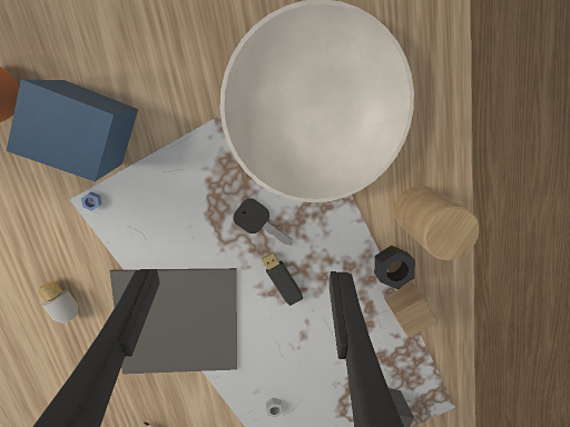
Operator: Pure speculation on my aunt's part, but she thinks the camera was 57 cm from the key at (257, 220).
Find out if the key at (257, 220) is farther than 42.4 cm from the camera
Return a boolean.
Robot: false
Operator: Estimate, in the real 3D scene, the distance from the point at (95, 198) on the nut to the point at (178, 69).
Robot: They're about 12.3 cm apart.
